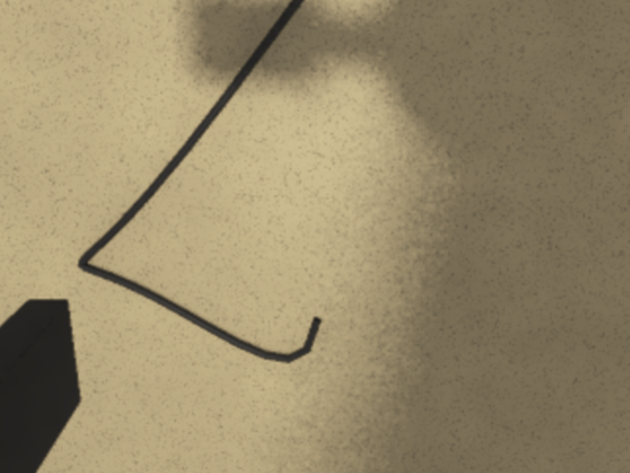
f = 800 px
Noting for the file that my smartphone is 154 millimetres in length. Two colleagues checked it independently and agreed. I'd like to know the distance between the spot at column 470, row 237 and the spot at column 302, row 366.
about 112 millimetres
